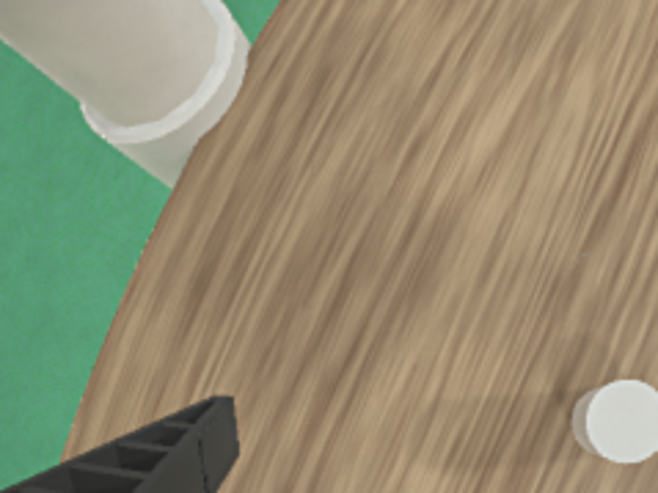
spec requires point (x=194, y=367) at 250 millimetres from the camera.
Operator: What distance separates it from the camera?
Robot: 290 millimetres
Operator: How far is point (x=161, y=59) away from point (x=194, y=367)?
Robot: 134 millimetres
